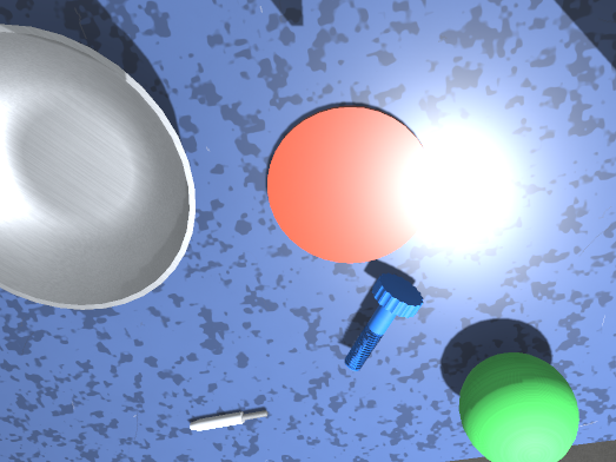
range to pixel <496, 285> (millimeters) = 297
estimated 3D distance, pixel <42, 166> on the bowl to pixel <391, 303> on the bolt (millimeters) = 203
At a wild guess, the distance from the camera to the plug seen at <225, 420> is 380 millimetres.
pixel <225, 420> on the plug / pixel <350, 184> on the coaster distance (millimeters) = 192
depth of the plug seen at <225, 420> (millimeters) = 352
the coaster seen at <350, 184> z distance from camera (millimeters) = 272
